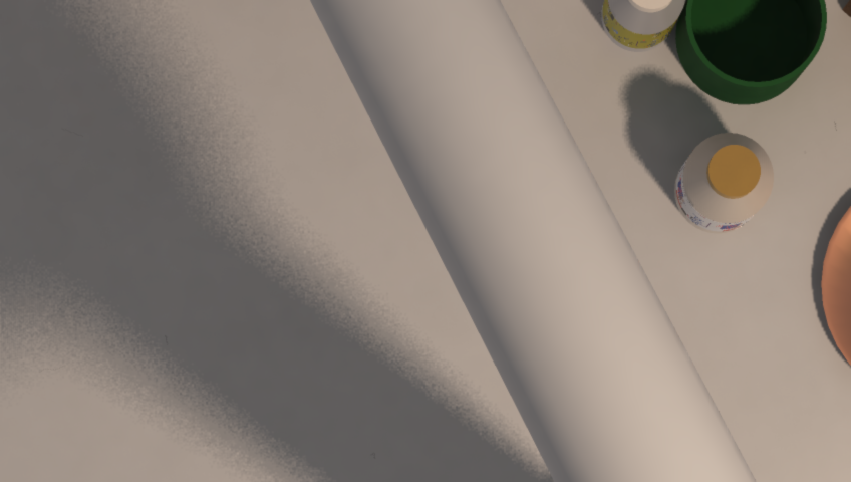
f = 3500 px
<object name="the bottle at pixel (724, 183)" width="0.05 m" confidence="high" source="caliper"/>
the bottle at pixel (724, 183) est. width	0.05 m.
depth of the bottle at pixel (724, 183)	1.98 m.
